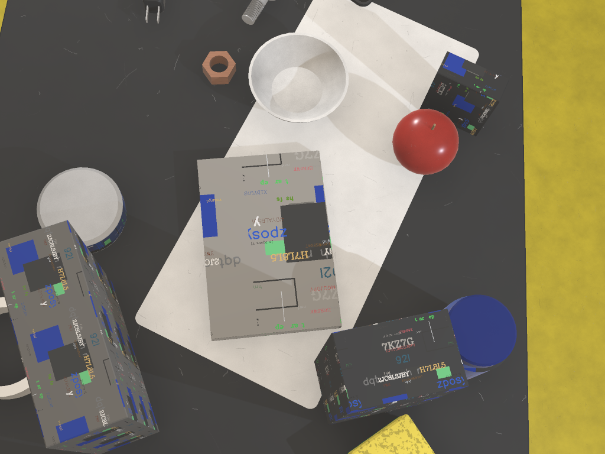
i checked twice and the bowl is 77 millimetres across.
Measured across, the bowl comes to 77 millimetres.
